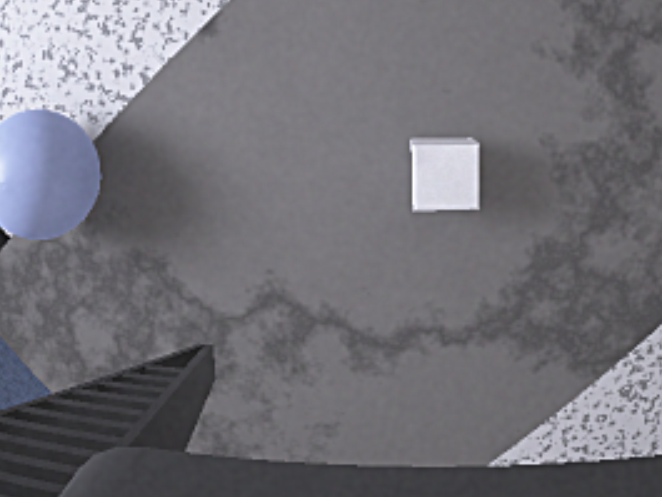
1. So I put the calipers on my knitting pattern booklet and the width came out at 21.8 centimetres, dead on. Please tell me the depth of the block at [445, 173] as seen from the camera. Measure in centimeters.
The block at [445, 173] sits about 30.3 centimetres away.
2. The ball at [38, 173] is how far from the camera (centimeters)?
About 29 centimetres.
